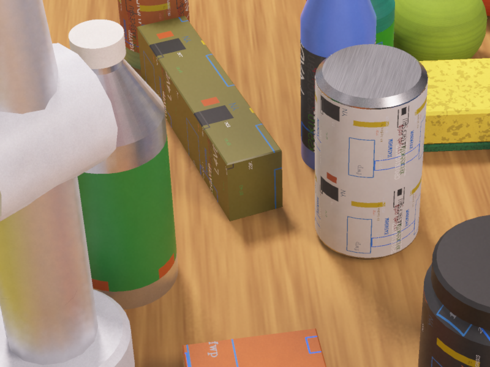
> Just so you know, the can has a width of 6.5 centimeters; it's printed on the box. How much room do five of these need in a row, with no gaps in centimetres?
32.5 centimeters.
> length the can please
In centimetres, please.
Approx. 13.4 centimeters.
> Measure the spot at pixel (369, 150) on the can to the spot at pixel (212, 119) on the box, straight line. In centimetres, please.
Approx. 14 centimeters.
